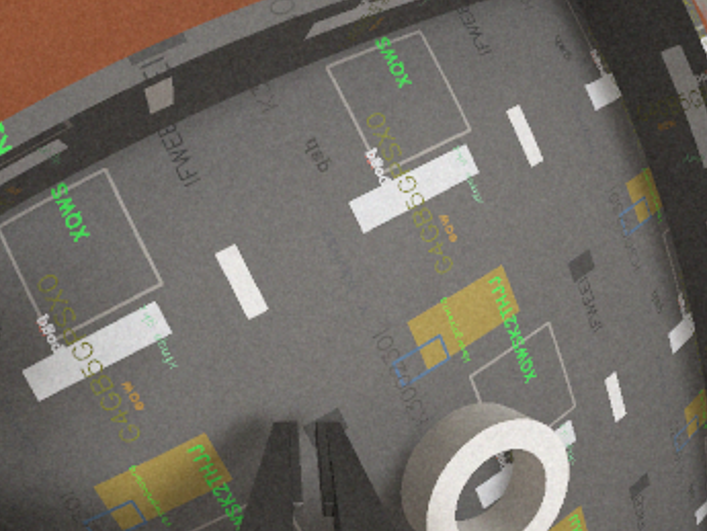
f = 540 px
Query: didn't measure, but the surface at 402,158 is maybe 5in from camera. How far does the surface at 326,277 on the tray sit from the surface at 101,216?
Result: I get 2.4in.
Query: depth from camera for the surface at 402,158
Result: About 5.9in from the camera.
